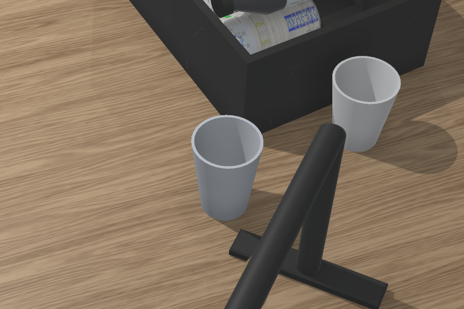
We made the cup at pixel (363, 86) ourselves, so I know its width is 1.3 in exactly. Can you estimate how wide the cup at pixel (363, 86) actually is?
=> Using the given value, 1.3 in.
